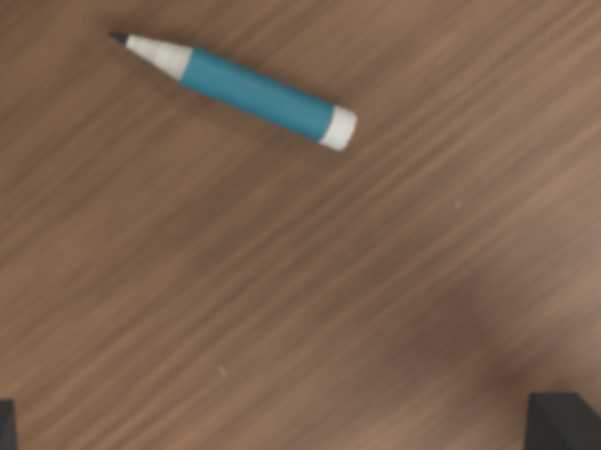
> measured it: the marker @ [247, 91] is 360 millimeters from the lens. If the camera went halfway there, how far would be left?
180 millimeters.
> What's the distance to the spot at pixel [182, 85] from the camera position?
Around 372 millimeters.
